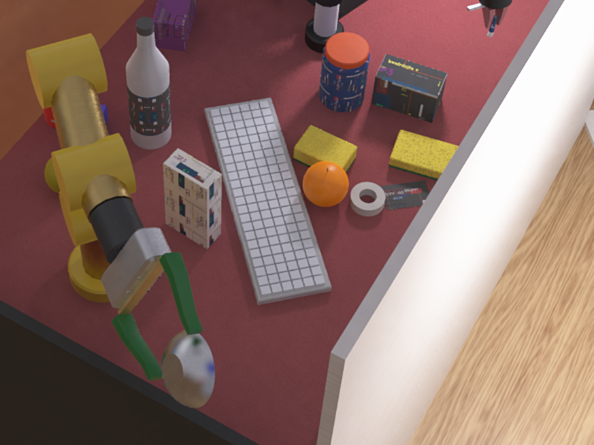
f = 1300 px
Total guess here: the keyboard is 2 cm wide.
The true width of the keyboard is 13 cm.
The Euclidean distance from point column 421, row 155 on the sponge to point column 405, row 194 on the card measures 8 cm.
